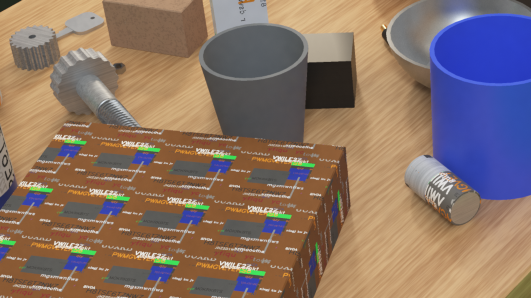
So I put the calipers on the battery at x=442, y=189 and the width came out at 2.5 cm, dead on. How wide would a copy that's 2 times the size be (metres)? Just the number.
0.05
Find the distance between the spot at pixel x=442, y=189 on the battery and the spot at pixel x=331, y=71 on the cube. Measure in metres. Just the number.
0.152
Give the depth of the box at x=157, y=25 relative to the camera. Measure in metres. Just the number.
0.989
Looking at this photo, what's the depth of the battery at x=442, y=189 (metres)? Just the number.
0.803
